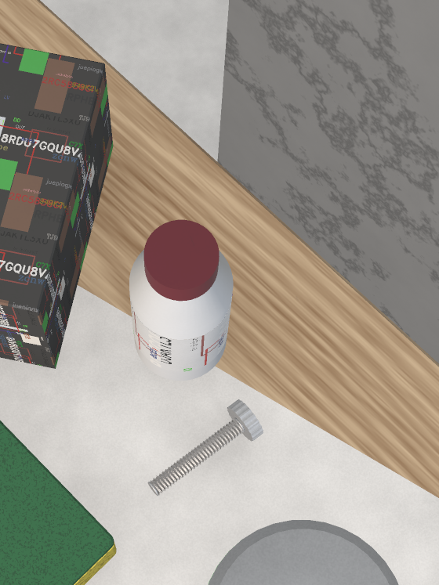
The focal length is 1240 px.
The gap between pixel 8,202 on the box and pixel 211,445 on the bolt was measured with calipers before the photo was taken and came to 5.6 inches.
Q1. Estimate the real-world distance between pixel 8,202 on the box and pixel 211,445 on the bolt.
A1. 5.6 inches

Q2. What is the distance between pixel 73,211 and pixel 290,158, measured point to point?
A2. About 21 inches

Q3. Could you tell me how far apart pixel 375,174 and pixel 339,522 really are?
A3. About 17.6 inches

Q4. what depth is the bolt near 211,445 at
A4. About 22 inches

